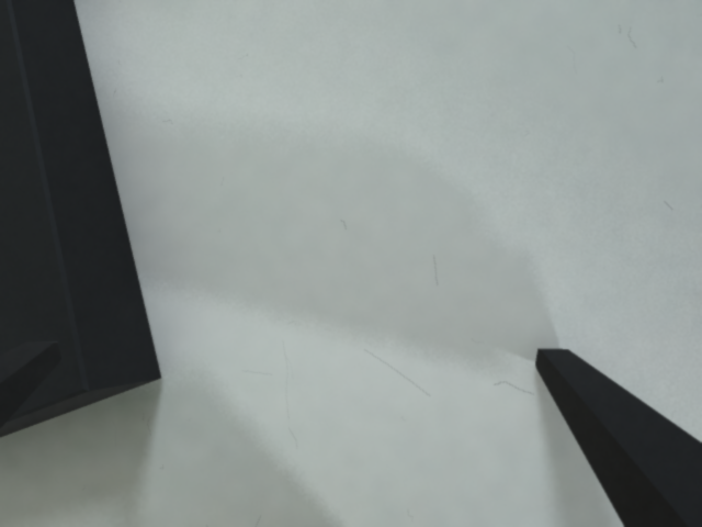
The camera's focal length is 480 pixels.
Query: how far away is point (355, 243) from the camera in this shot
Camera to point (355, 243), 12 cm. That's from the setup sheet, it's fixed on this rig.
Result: 12 cm
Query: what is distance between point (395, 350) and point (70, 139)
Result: 11 cm
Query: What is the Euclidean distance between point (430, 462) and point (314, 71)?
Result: 10 cm
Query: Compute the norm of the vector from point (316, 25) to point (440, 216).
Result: 6 cm
